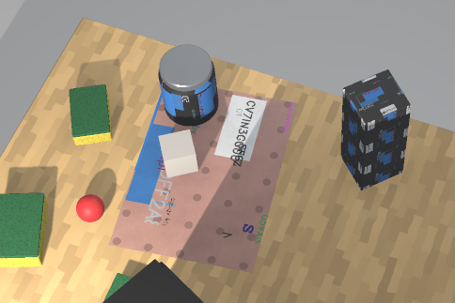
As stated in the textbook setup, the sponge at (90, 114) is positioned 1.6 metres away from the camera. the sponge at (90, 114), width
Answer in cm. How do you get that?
Distance = 160.0 cm (given)
Edges: (71, 116), (109, 113)
Size in the image = sqrt((109 - 71)^2 + (116 - 113)^2) = 38 px
Focal length ≈ 1210 px
Actual size = distance * size in the image / focal length = 160.0 * 38 / 1210 = 5.0 cm
